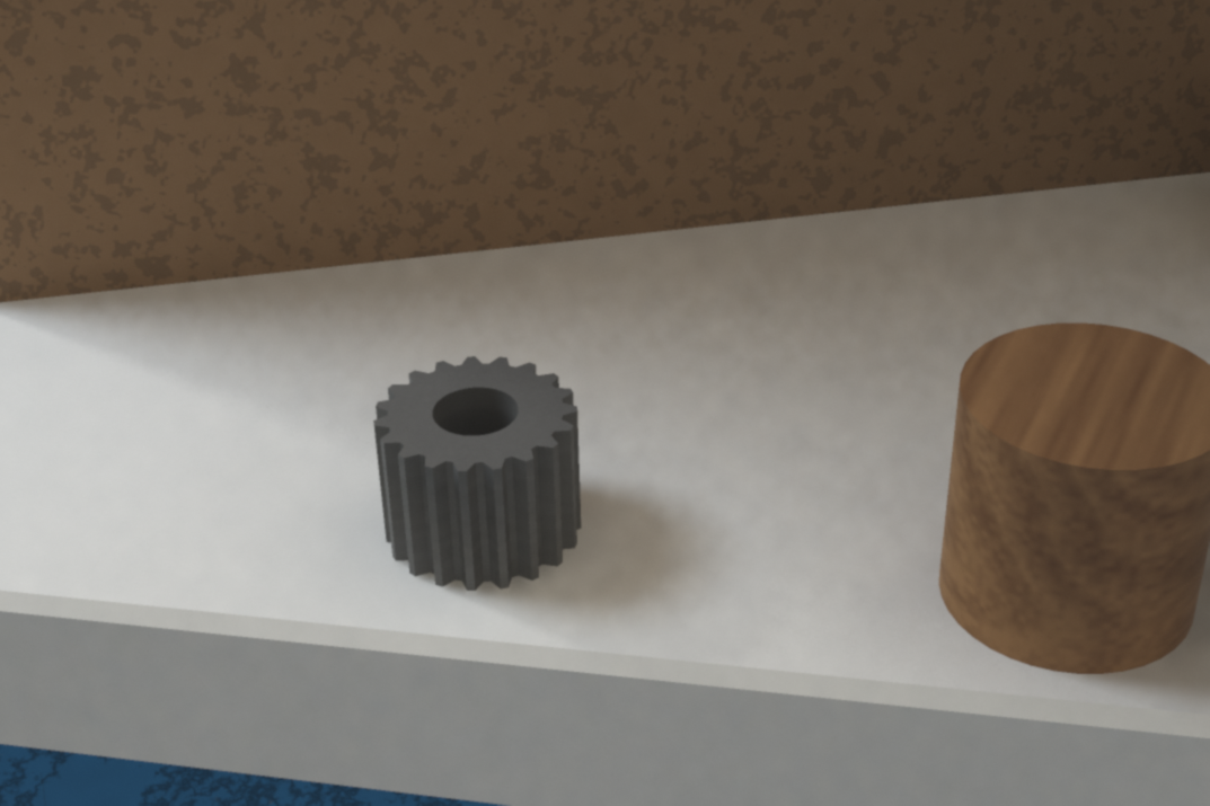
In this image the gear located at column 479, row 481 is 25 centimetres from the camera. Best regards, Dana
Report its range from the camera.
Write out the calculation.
Depth = 25.0 cm (from the question)
So the depth is 25.0 cm.
